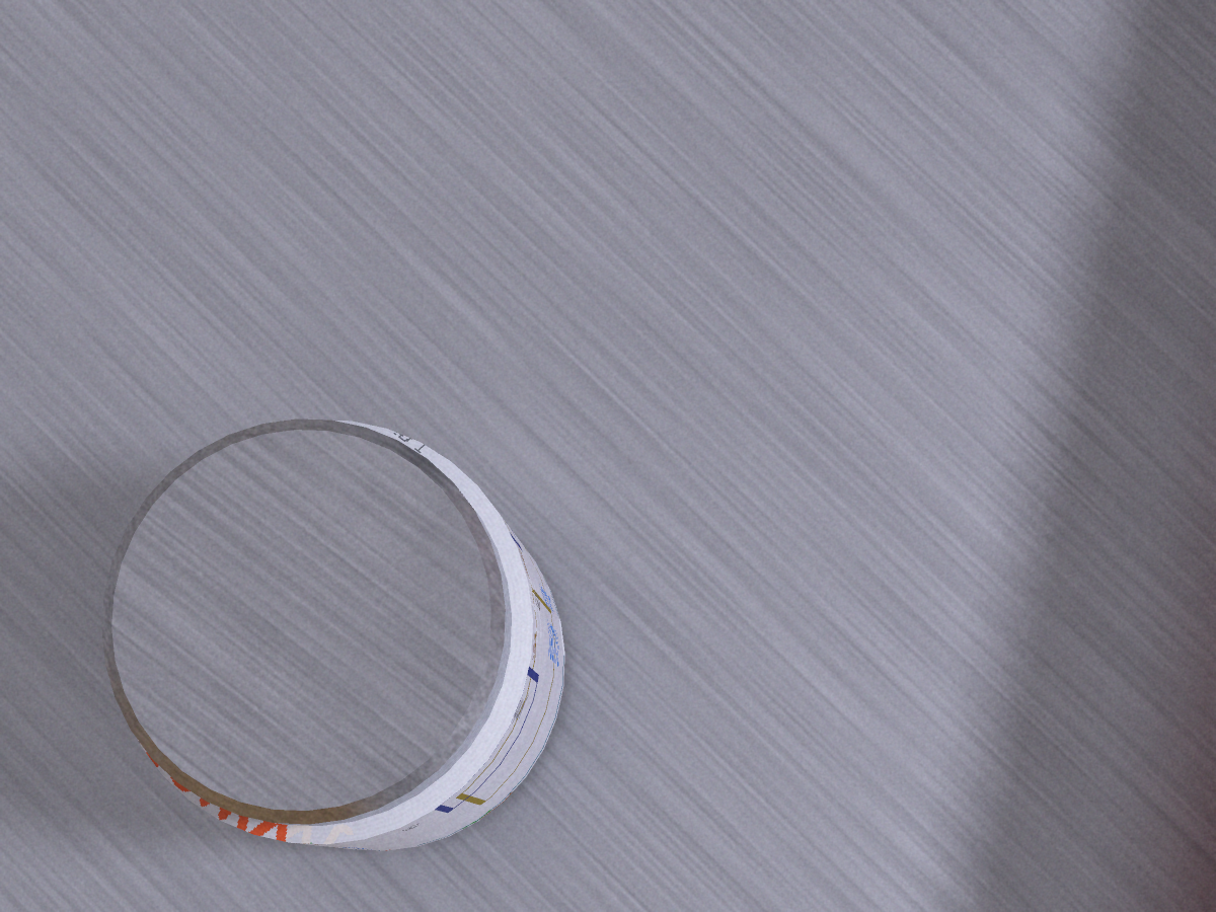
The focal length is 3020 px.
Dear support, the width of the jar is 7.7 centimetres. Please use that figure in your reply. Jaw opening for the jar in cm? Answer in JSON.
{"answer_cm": 7.7}
